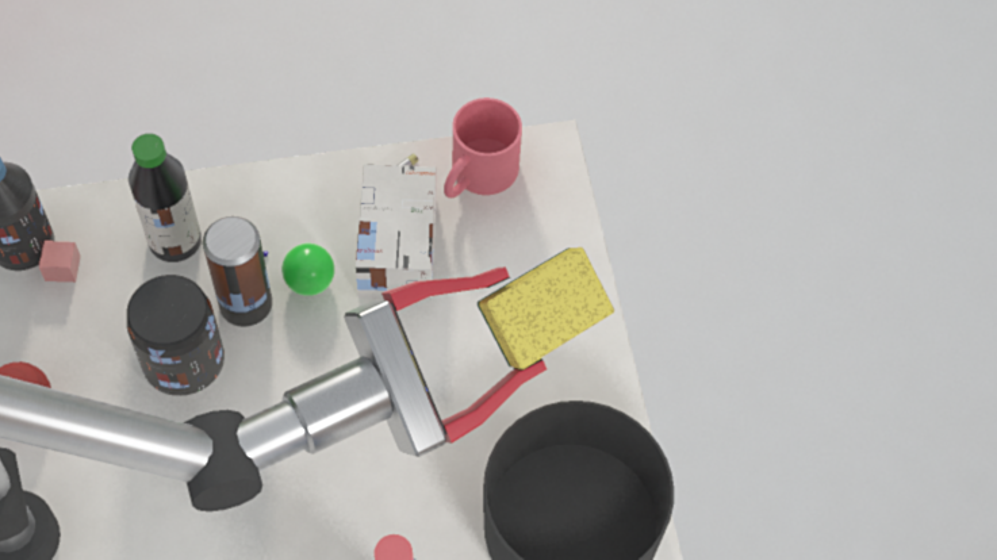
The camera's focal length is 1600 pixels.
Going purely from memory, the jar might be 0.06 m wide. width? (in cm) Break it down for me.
Depth ≈ 146.9 cm
Endpoints: (134, 348), (215, 321)
Apparent size = √((215 − 134)² + (348 − 321)²) = 85 px
True size = depth × apparent size / focal length = 146.9 × 85 / 1600 = 7.8 cm
